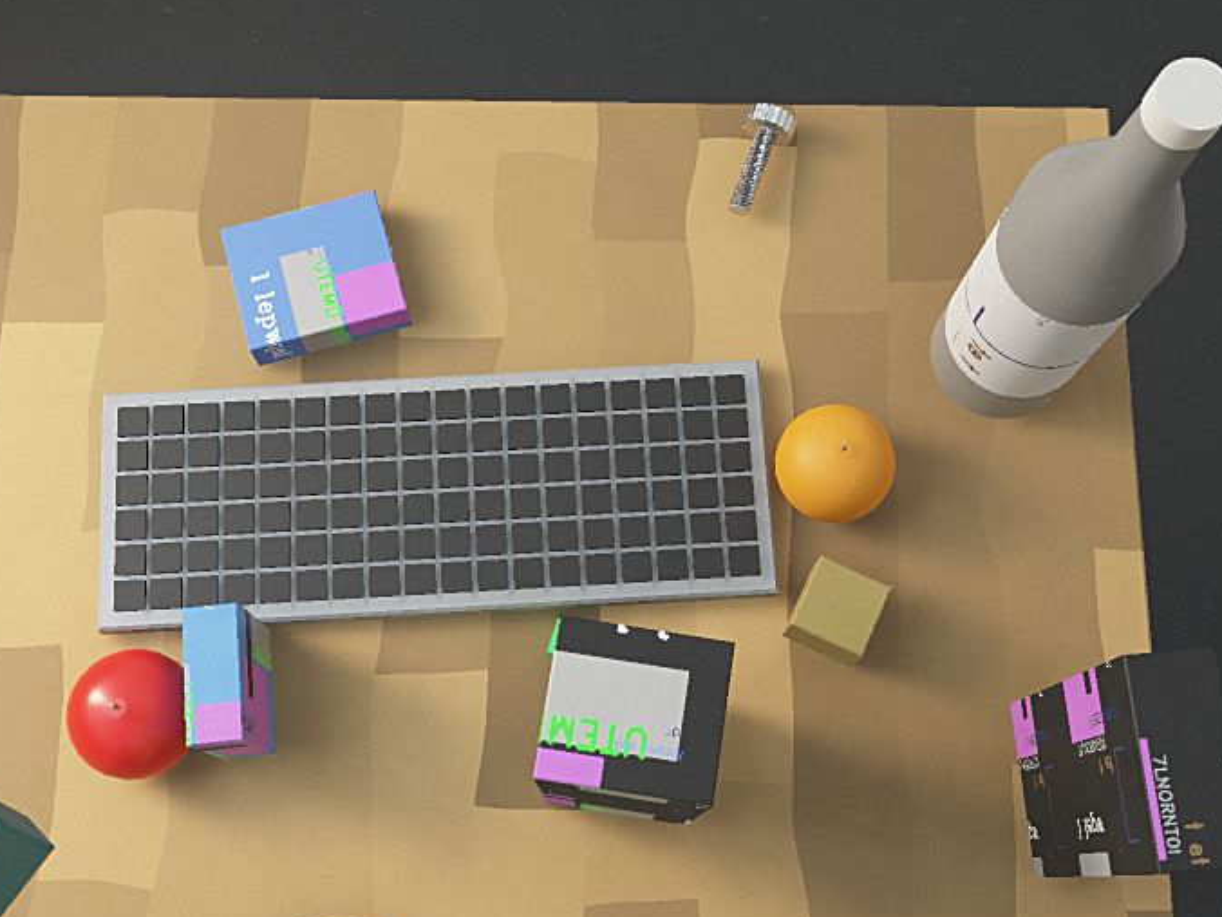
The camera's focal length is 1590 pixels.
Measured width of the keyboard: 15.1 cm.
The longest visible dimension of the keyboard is 41.8 cm.
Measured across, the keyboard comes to 15.1 cm.
